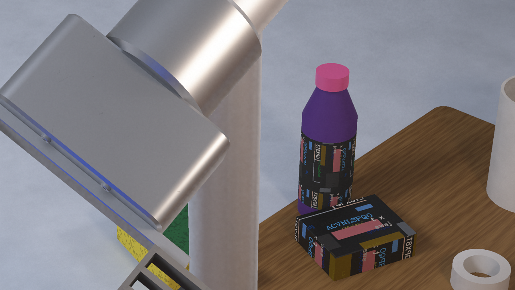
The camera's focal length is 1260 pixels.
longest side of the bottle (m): 0.137
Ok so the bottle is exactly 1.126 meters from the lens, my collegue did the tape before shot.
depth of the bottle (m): 1.126
